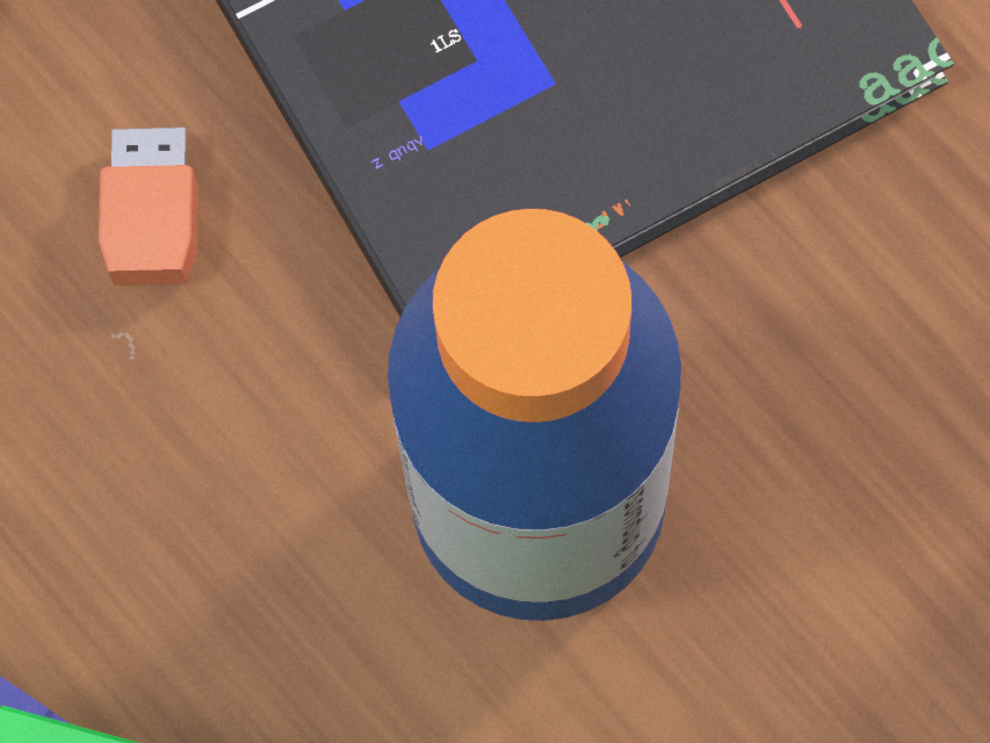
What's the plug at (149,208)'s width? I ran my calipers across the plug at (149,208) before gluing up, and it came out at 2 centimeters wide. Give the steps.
Physical span: about 2.0 cm (as stated)
No estimate is needed, so the answer is 2.0 cm.
